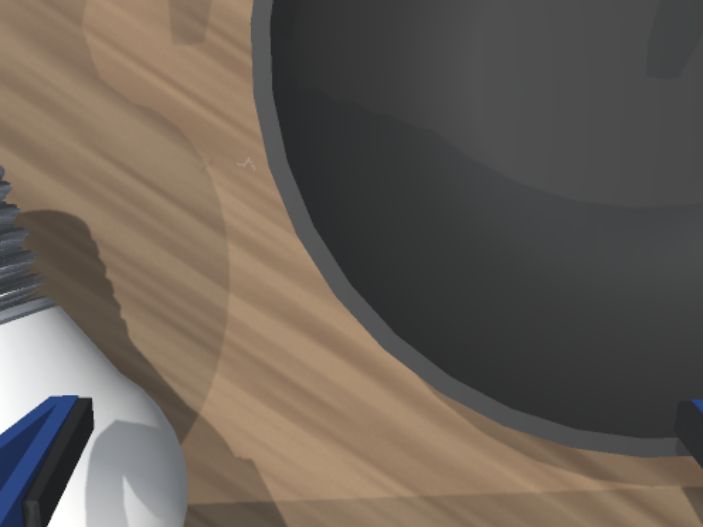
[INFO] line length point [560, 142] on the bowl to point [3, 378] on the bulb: 10.6 cm
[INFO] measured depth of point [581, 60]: 16.8 cm
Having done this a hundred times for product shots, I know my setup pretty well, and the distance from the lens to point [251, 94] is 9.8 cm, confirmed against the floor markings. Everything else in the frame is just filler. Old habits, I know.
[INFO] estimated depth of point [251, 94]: 9.8 cm
